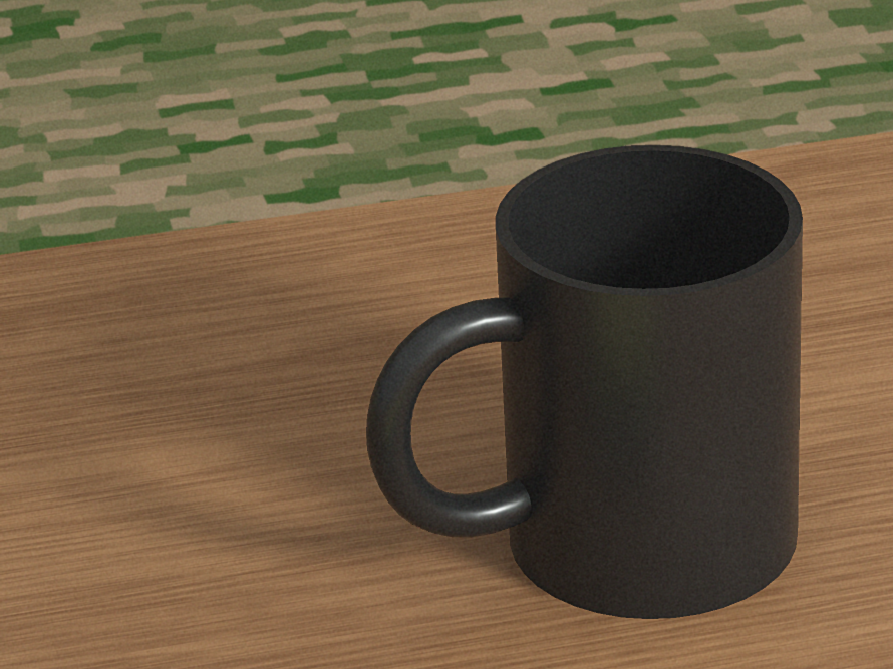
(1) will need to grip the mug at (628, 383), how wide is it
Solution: 0.097 m
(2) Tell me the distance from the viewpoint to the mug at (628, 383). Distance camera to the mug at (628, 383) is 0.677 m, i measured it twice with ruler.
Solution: 0.677 m
